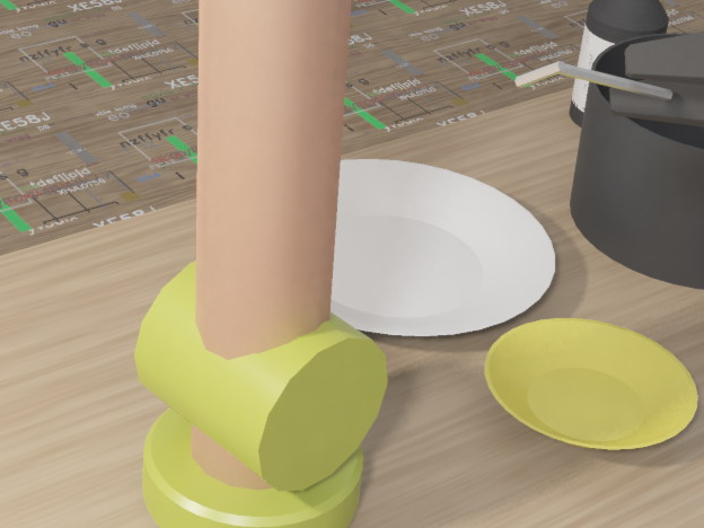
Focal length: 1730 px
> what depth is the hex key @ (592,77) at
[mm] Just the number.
819
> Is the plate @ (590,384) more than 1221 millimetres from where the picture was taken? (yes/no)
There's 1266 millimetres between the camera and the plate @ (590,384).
Yes.
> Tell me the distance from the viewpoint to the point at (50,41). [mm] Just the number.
3565
